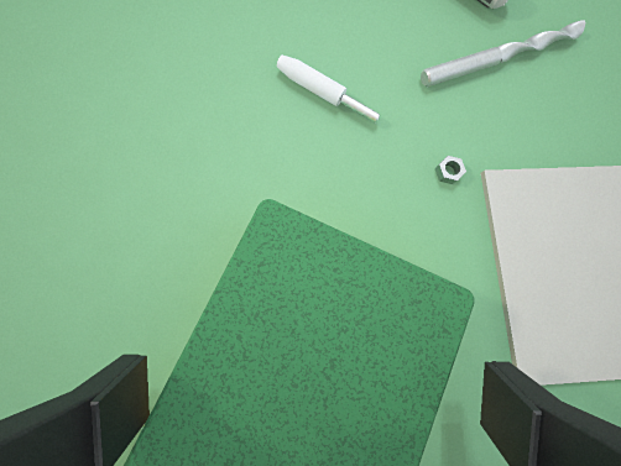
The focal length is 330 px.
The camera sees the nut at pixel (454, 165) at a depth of 135 millimeters.
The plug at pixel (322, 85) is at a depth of 133 millimeters.
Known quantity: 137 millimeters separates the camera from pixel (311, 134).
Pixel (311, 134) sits 137 millimeters from the camera.
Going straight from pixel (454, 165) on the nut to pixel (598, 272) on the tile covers 69 millimeters.
